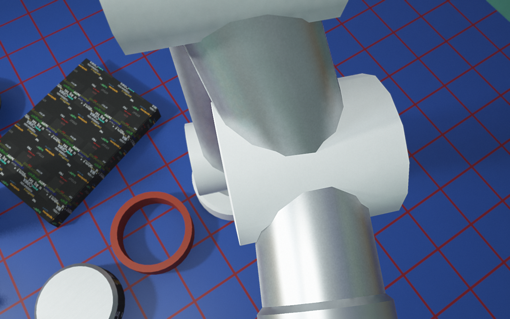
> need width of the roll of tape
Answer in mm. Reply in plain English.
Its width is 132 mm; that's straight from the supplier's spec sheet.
132 mm wide.
